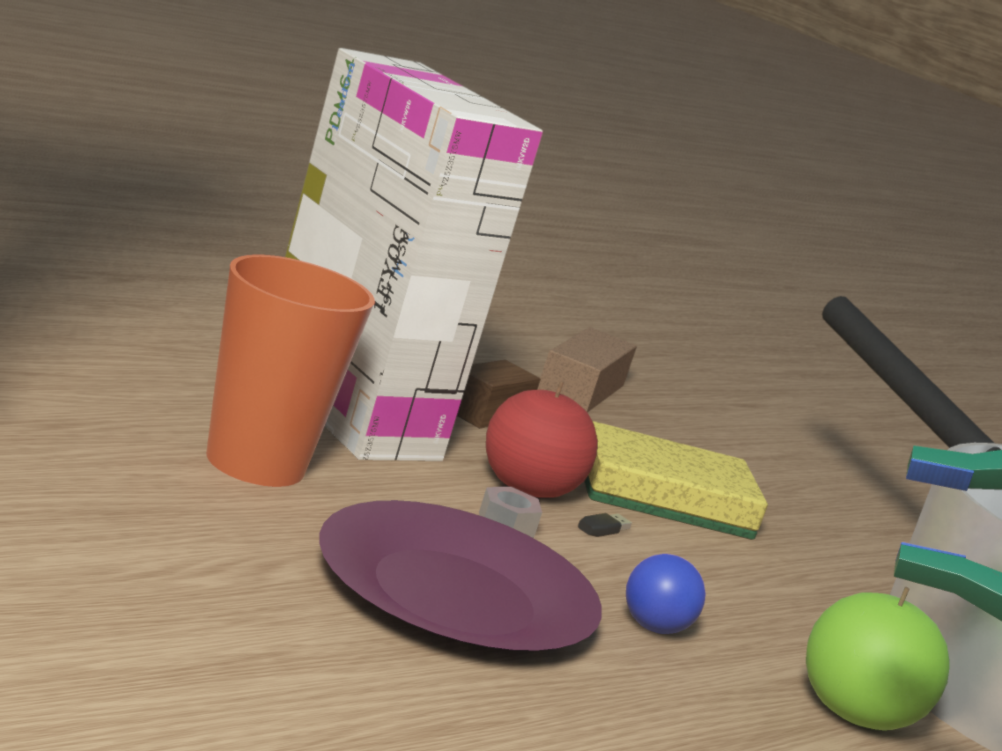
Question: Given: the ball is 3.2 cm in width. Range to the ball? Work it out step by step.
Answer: Actual size = 3.2 cm (from the question)
Edge pixels: (630, 611), (700, 576)
Size in pixels = sqrt((700 - 630)^2 + (611 - 576)^2) = 78 px
Focal length: about 1640 px
Distance from the camera = focal length * actual size / size in pixels = 1640 * 3.2 / 78 = 67.3 cm
